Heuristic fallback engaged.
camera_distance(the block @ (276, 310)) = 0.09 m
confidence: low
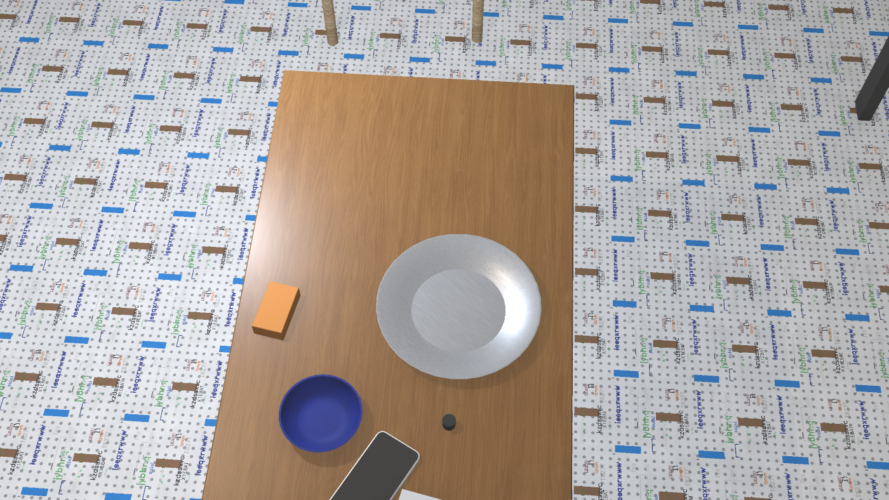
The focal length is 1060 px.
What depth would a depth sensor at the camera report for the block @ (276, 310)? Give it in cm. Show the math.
Real size: about 5.3 cm
Edge pixels: (260, 304), (292, 316)
Apparent size = sqrt((292 - 260)^2 + (316 - 304)^2) = 34 px
Depth = focal length * real size / apparent size = 1060 * 5.3 / 34 = 165.2 cm
